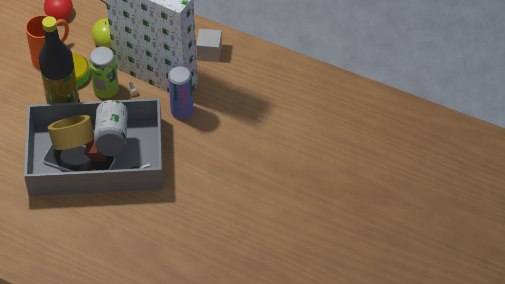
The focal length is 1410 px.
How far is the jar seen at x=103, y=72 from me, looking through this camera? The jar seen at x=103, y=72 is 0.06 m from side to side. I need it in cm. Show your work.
True size = 6.0 cm (your figure)
Edge pixels: (91, 74), (116, 70)
Size in the image = √((116 - 91)² + (74 - 70)²) = 25 px
Distance = focal length · true size / size in the image = 1410 · 6.0 / 25 = 338.4 cm
